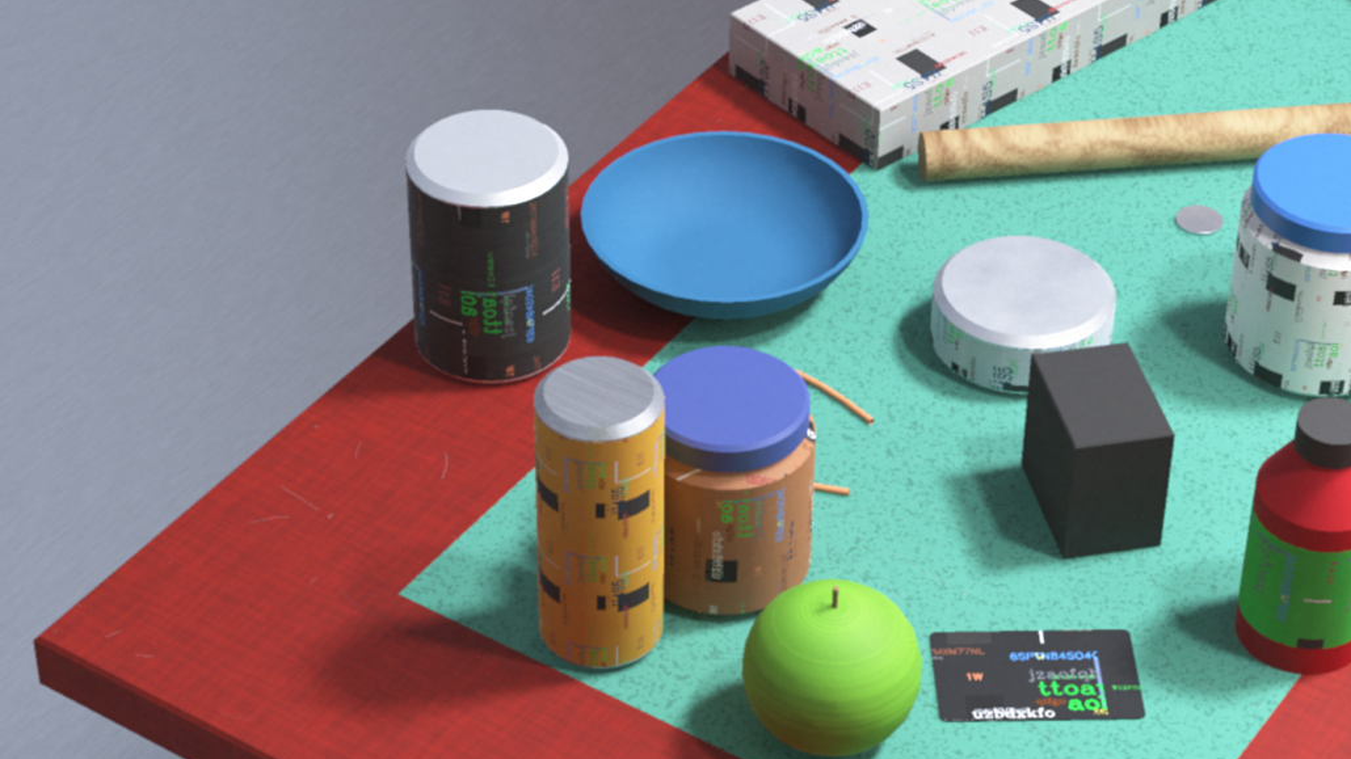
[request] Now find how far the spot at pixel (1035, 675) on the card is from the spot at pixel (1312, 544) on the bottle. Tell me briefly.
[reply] That's roughly 0.13 metres.
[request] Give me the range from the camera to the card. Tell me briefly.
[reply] It's about 1.45 metres away.
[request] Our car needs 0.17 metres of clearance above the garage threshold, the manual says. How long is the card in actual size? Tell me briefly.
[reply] 0.09 metres or so.
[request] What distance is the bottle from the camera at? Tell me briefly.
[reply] Roughly 1.4 metres from the viewpoint.
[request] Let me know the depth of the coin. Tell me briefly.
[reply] Its depth is about 1.7 metres.
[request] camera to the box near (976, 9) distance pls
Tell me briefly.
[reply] Its depth is about 1.78 metres.
